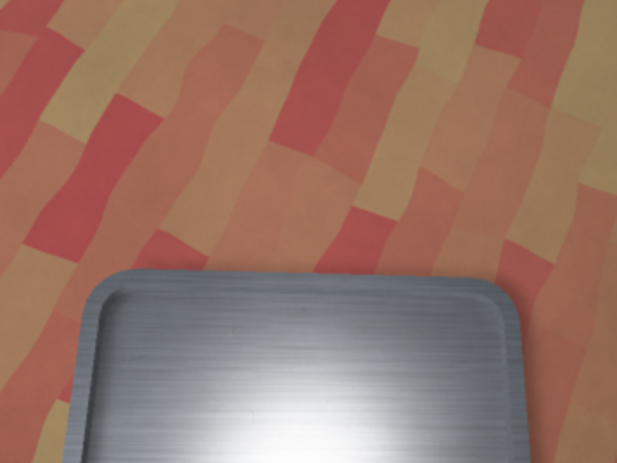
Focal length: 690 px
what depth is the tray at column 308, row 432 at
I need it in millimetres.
Approx. 320 mm.
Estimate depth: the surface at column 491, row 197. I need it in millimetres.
Approx. 371 mm.
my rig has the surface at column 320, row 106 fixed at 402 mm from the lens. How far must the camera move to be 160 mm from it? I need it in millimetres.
242 mm.
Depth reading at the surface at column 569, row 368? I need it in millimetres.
Approx. 345 mm.
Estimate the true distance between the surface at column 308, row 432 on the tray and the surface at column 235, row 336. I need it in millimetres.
Approx. 60 mm.
